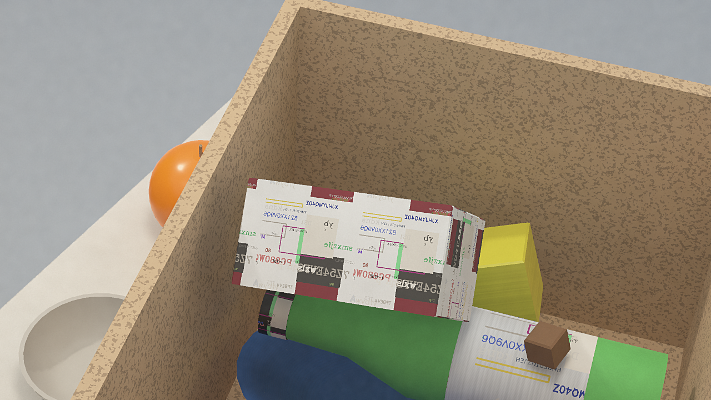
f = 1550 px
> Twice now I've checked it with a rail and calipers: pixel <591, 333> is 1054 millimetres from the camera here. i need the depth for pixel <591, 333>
1054 millimetres, going by the figure you gave.
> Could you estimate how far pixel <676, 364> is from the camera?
The camera is 1038 millimetres from pixel <676, 364>.
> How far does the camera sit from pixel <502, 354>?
It's 857 millimetres away.
